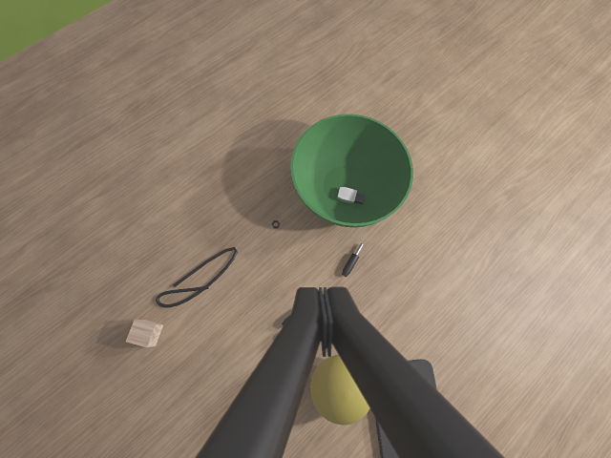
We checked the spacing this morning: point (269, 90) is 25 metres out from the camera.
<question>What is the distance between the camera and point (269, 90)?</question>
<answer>That 25 metres doesn't fit this picture. I'd estimate 0.48 metres.</answer>
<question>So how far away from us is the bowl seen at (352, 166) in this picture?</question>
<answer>0.446 metres, roughly.</answer>
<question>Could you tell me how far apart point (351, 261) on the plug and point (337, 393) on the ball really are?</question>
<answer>I get 0.153 metres.</answer>
